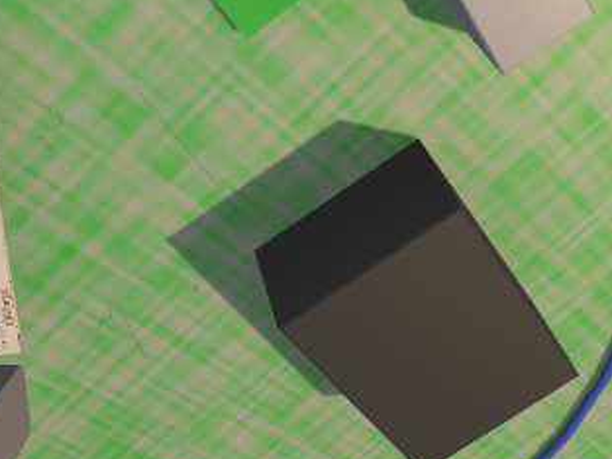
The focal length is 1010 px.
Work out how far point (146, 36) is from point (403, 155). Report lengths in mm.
About 90 millimetres apart.
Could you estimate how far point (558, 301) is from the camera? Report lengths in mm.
The depth is 387 millimetres.
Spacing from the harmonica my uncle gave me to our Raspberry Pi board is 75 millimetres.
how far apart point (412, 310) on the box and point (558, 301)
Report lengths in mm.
~96 millimetres
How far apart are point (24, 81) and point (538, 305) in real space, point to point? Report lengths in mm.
About 205 millimetres, straight-line.
